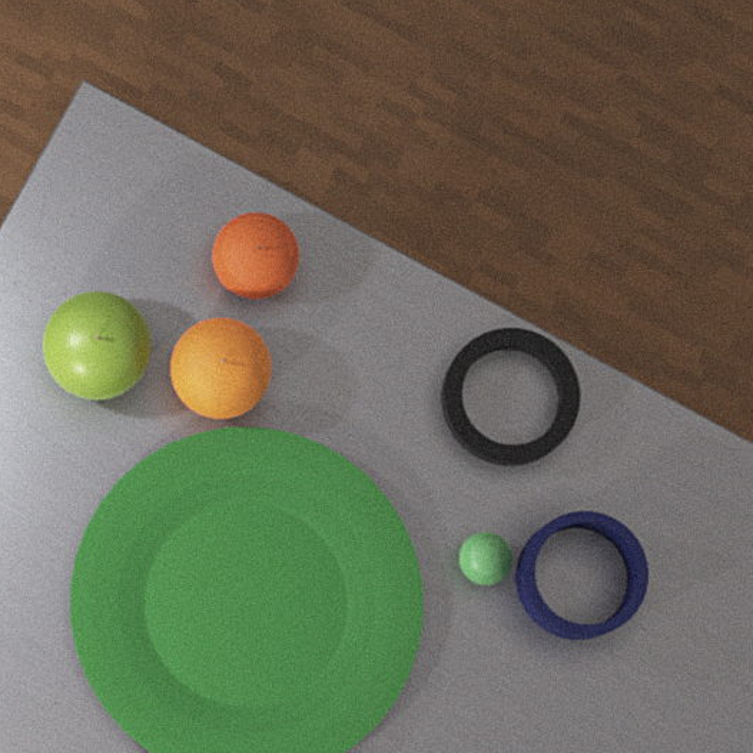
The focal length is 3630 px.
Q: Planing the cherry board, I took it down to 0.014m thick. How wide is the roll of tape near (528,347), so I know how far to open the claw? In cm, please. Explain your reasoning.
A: Distance ≈ 274.8 cm
Endpoints: (461, 445), (558, 348)
Span in pixels = √((558 − 461)² + (445 − 348)²) = 137 px
Physical span = distance × span in pixels ÷ focal length = 274.8 × 137 ÷ 3630 = 10.4 cm
